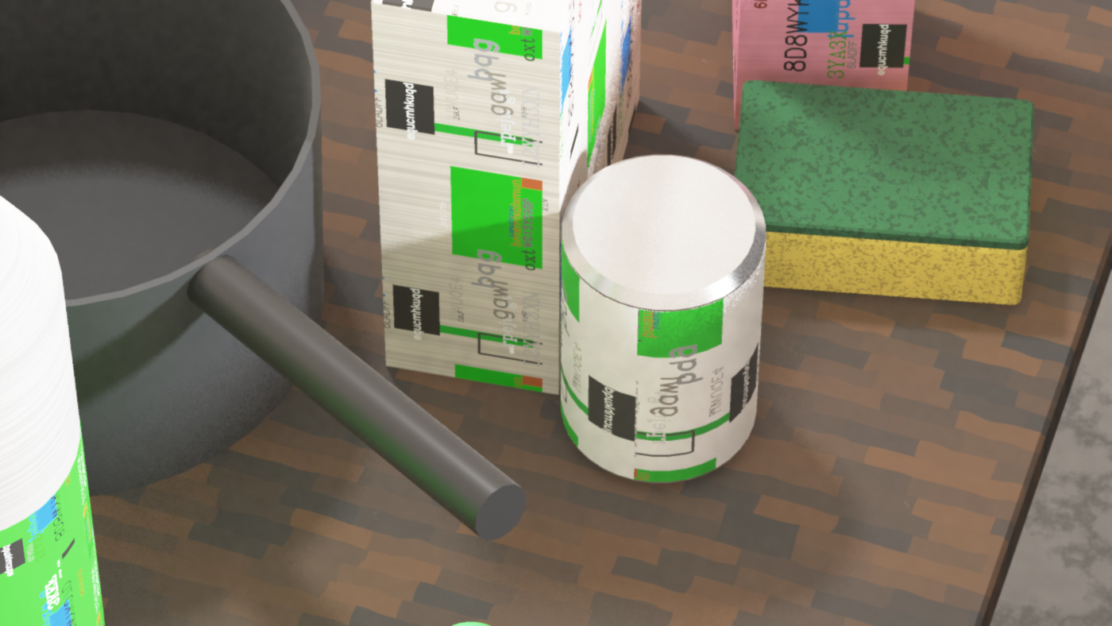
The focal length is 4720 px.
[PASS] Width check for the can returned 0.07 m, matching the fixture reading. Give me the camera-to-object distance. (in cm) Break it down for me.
Actual size = 7.0 cm, as given
Endpoints: (562, 318), (761, 319)
Size in pixels = √((761 − 562)² + (319 − 318)²) = 199 px
Distance from the camera = focal length × actual size ÷ size in pixels = 4720 × 7.0 ÷ 199 = 166.0 cm
